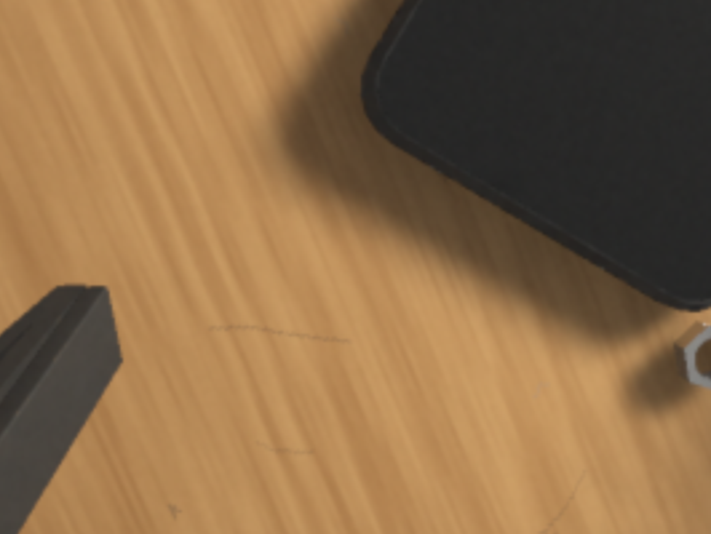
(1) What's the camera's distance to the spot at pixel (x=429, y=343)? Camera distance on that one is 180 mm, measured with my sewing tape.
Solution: 180 mm
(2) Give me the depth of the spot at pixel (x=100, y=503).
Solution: 178 mm
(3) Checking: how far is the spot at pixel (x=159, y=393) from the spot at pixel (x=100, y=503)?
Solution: 17 mm
